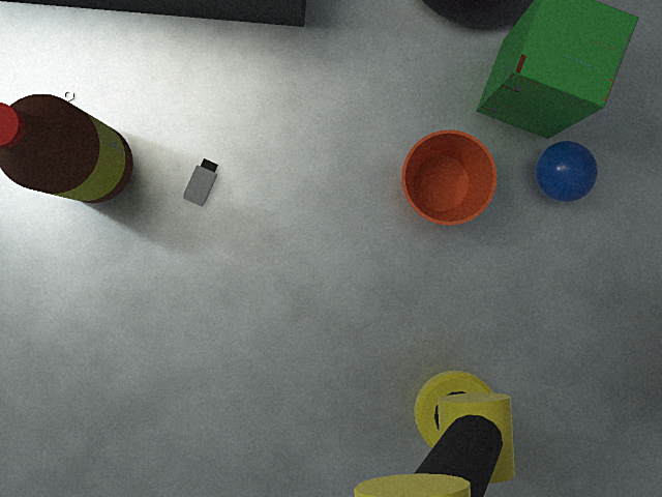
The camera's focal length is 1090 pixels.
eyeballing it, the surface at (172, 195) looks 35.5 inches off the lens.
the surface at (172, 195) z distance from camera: 40.9 inches
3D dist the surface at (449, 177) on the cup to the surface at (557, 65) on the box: 9.1 inches
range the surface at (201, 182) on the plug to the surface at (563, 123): 13.3 inches
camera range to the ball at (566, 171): 38.7 inches
